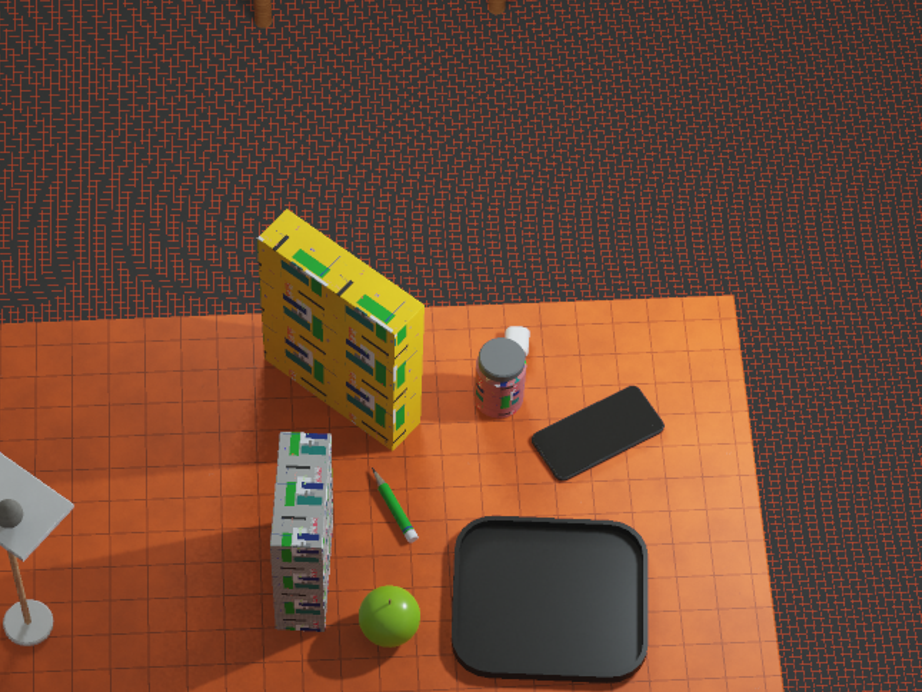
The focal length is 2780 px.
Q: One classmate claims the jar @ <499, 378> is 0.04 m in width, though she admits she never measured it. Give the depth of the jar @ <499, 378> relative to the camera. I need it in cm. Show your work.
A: Actual size ≈ 5.9 cm
Opposite edges: (475, 375), (523, 379)
Size in the image = √((523 − 475)² + (379 − 375)²) = 48 px
Depth = focal length × actual size / size in the image = 2780 × 5.9 / 48 = 341.7 cm
